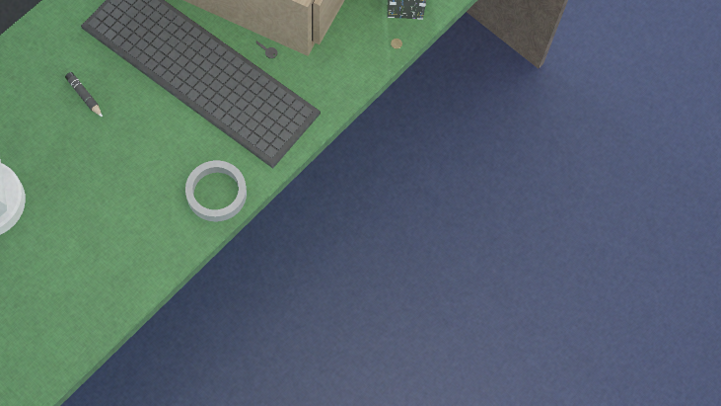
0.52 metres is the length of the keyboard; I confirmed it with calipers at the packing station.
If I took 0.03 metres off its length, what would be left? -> That comes to 0.49 metres.
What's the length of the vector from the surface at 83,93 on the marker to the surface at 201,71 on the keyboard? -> It comes to 0.25 metres.
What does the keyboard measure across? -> 0.16 metres wide.
